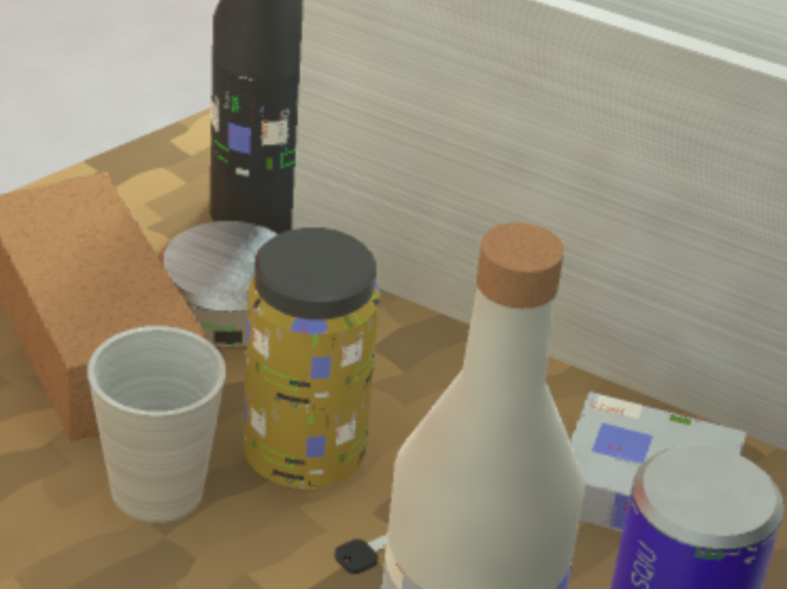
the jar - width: 6.4 centimetres.
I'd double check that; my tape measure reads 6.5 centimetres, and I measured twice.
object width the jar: 6.5 centimetres.
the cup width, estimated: 6.2 centimetres.
